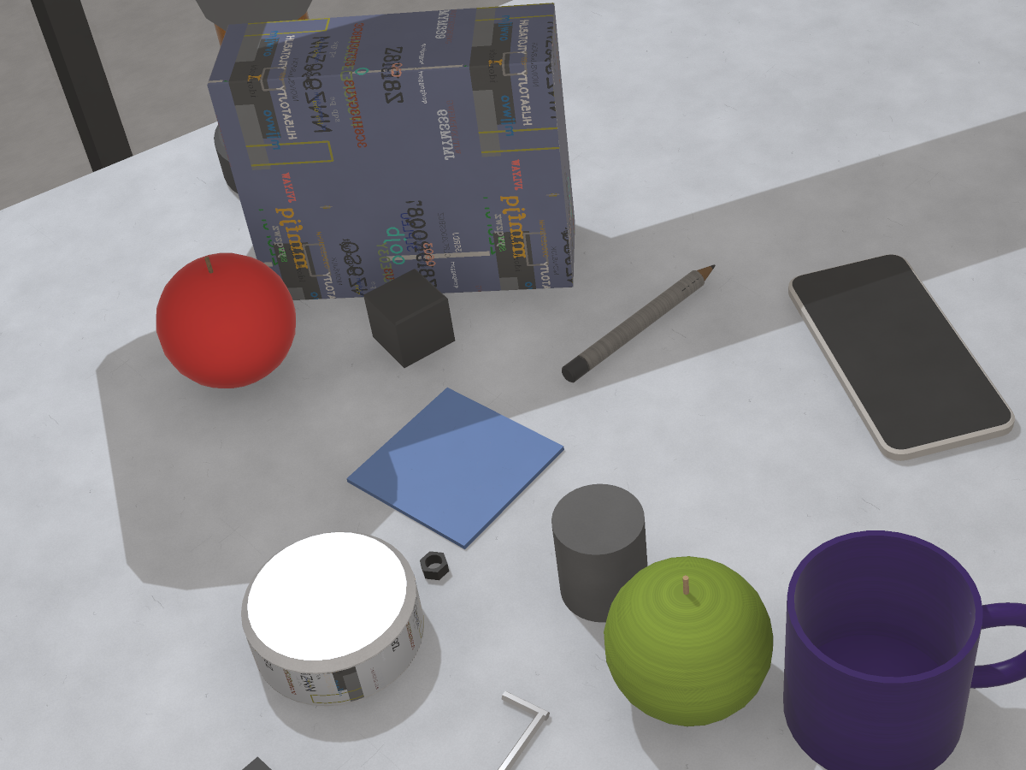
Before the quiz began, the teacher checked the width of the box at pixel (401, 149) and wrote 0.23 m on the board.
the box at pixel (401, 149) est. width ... 0.23 m
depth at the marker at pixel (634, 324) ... 1.032 m
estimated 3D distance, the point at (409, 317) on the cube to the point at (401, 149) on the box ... 0.113 m
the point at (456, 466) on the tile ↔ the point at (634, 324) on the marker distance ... 0.167 m
